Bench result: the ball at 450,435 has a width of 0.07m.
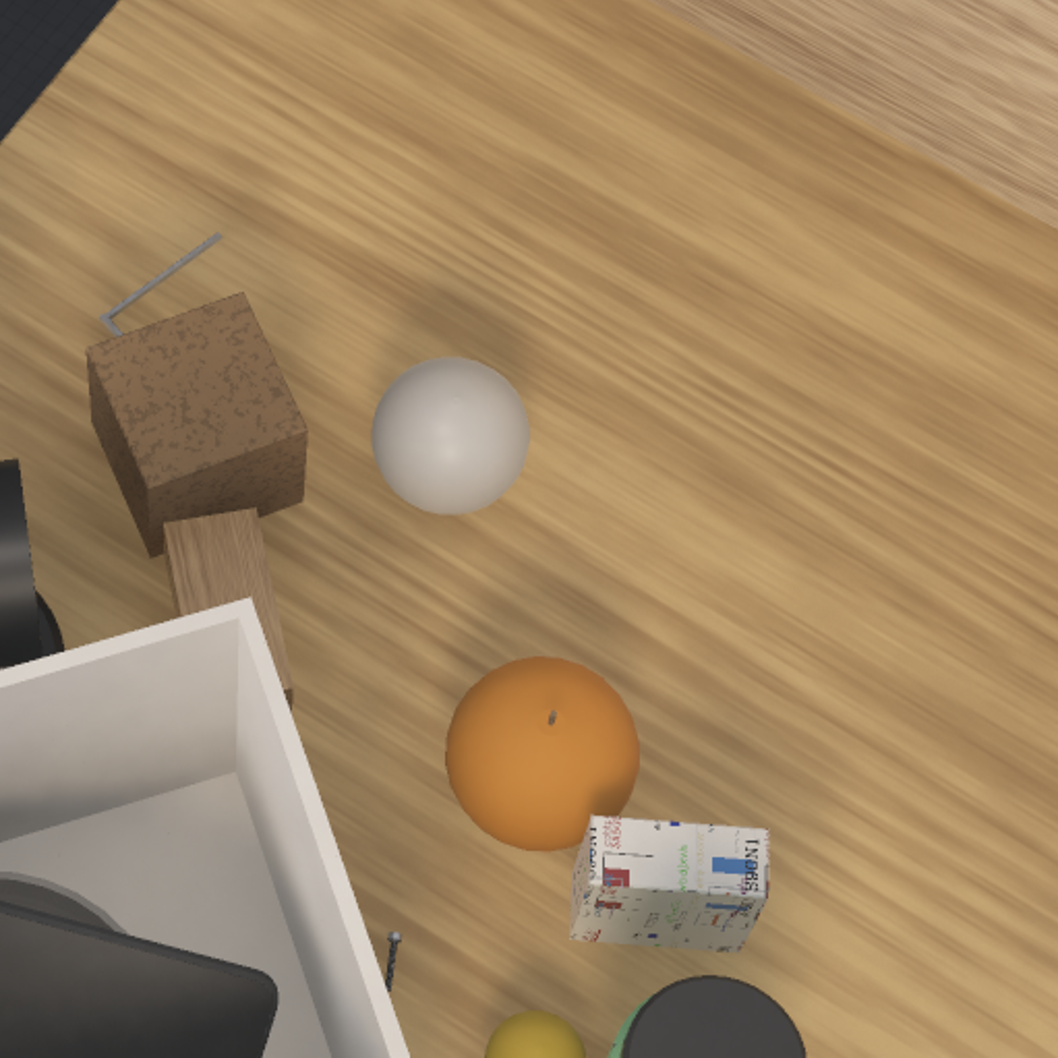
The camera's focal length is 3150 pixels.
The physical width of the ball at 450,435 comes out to 0.07m.
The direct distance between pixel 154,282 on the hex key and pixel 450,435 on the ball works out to 0.18m.
